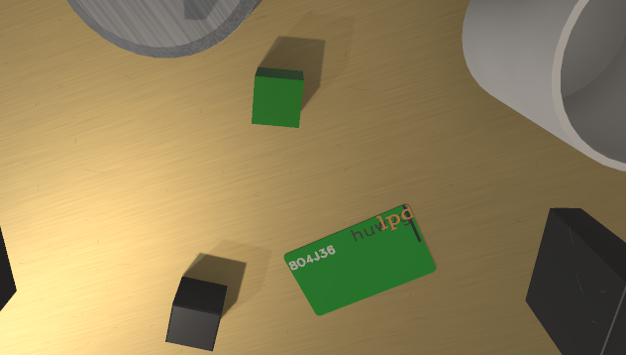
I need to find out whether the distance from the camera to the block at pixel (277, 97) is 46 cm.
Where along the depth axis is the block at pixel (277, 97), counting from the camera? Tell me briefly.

Looks like 25 cm.

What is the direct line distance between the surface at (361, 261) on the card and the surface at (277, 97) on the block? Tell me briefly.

The distance is about 13 cm.

